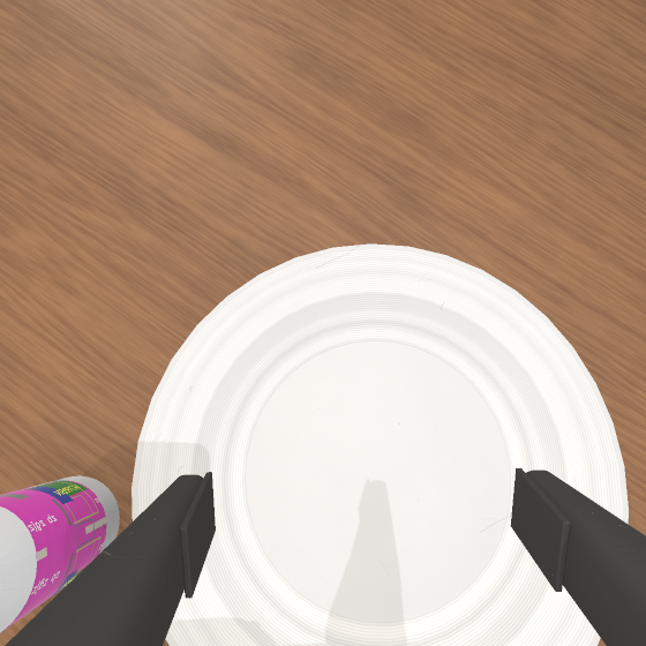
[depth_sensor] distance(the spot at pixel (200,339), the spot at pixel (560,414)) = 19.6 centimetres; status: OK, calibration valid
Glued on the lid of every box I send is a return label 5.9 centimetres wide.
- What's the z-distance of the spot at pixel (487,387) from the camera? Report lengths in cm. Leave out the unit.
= 23.4
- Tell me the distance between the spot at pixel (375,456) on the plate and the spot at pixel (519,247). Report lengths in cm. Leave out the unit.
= 15.5
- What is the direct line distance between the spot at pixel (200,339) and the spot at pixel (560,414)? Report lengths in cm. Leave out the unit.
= 19.6
